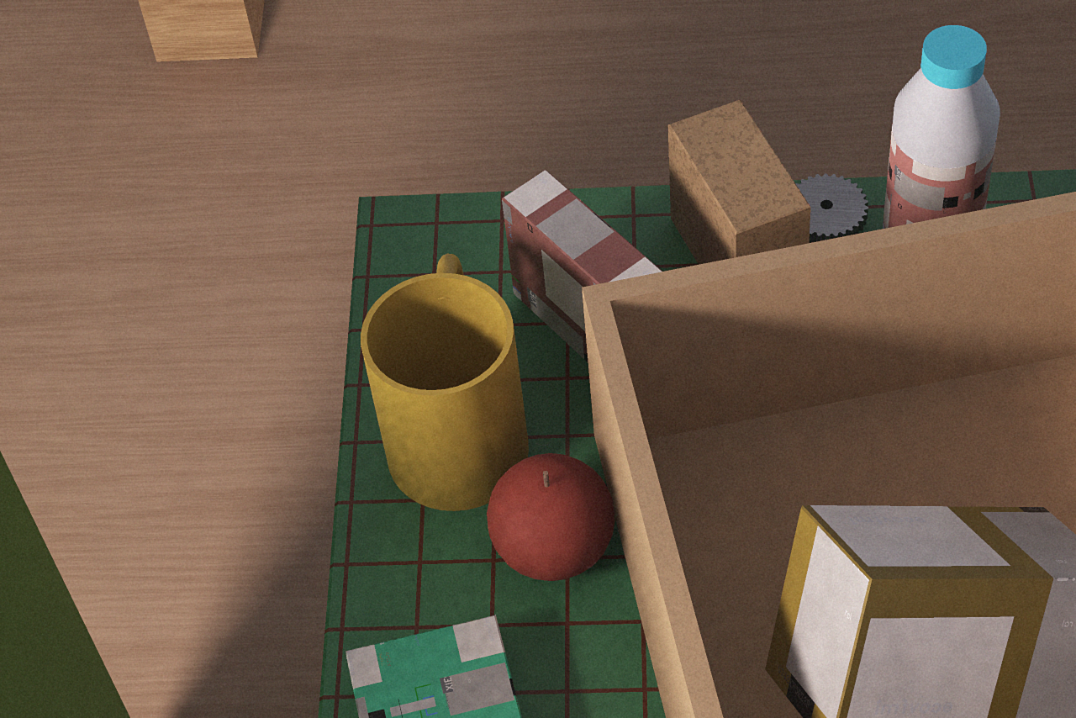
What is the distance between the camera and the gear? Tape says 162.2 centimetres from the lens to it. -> 162.2 centimetres
